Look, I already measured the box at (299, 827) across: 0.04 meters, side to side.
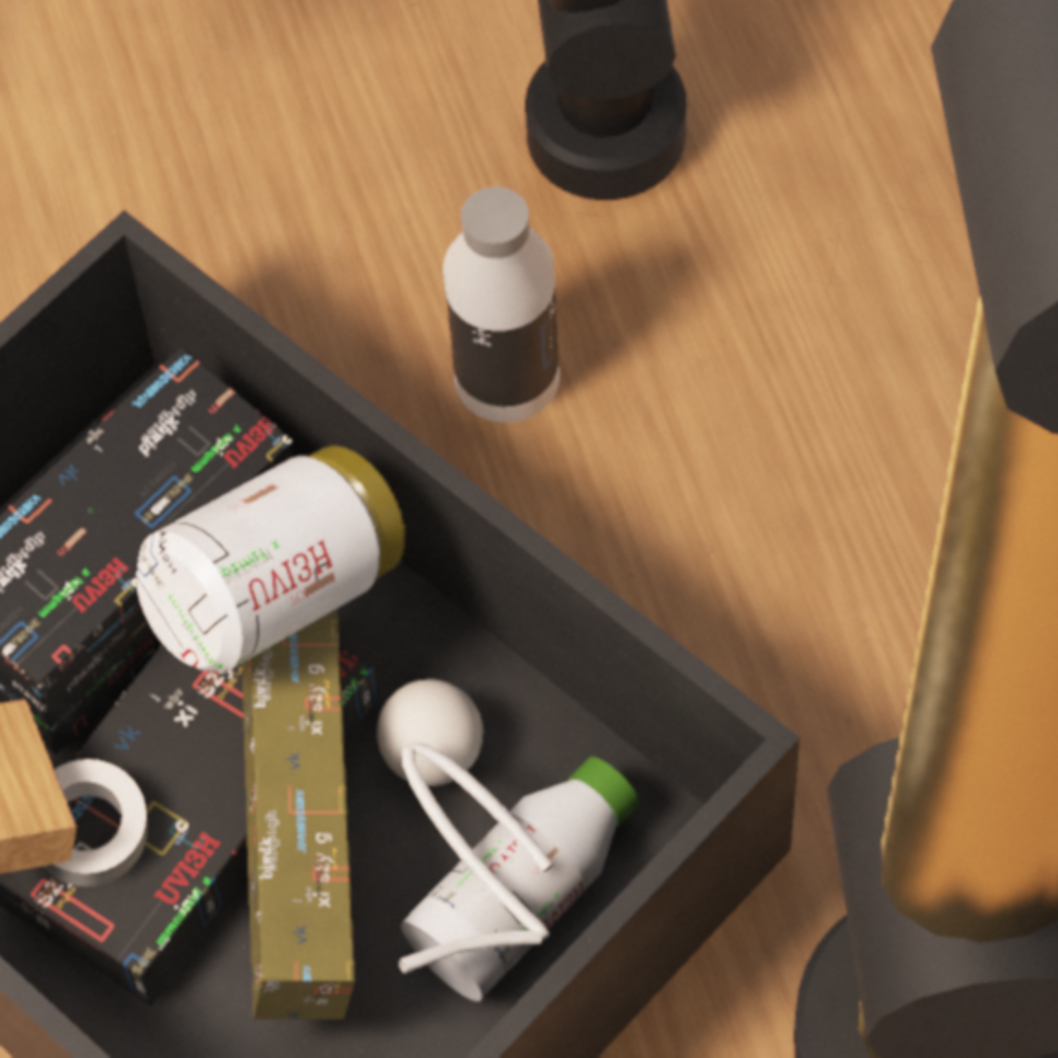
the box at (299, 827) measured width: 0.04 meters.
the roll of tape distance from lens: 1.49 meters.
